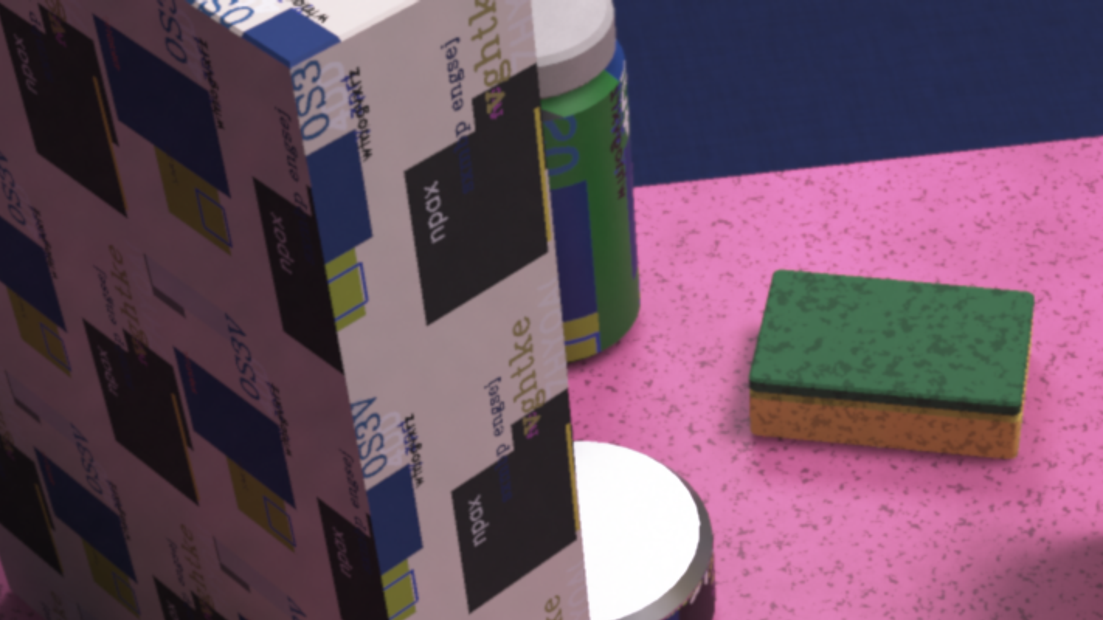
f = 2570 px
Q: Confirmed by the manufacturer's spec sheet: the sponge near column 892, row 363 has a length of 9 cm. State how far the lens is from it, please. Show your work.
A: Real span ≈ 9.0 cm (from the question)
Endpoints: (755, 350), (1028, 376)
Apparent span = √((1028 - 755)² + (376 - 350)²) = 274 px
Distance = focal length · real span / apparent span = 2570 · 9.0 / 274 = 84.4 cm
